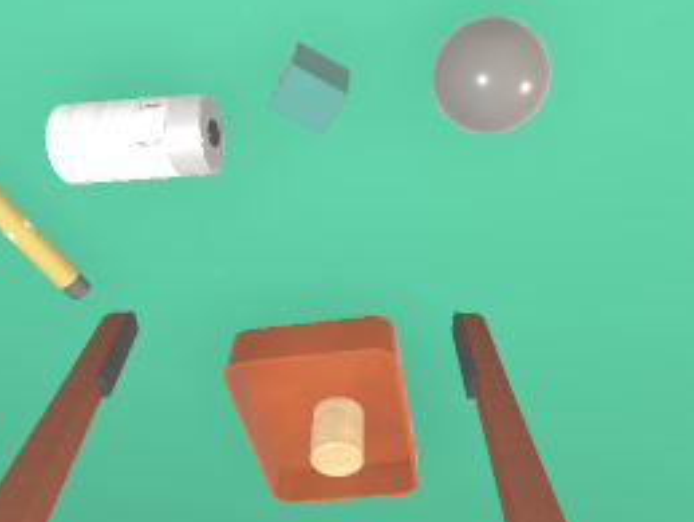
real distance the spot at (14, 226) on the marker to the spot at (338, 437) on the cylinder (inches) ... 8
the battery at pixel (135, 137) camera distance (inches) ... 8
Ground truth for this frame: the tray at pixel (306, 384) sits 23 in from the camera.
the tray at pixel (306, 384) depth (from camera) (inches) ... 23
